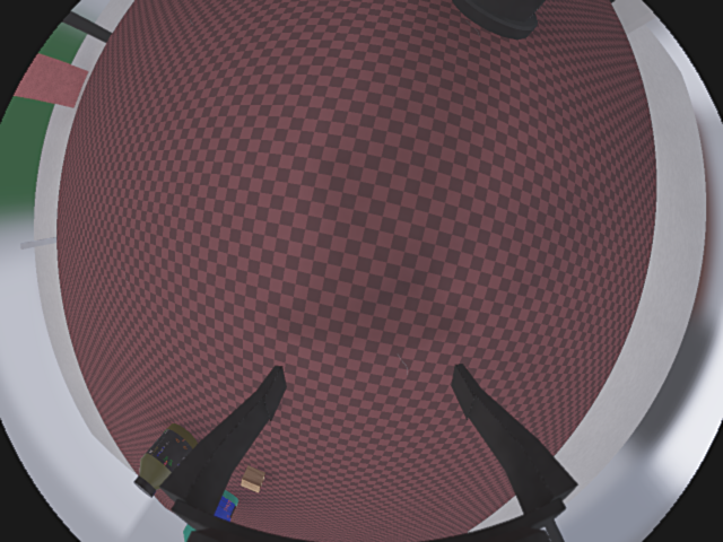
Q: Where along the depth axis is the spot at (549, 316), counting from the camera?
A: Around 17.2 centimetres
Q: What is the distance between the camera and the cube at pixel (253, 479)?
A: Around 21.1 centimetres
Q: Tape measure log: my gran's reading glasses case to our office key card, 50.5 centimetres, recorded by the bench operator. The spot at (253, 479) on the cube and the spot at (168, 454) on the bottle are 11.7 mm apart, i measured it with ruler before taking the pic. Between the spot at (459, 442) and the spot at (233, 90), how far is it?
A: Around 40.5 centimetres
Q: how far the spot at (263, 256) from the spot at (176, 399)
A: Around 23.6 centimetres
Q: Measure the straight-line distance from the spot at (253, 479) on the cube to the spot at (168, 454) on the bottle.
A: I think there's been a mix-up: it looks like 11.7 centimetres, not 11.7 mm.
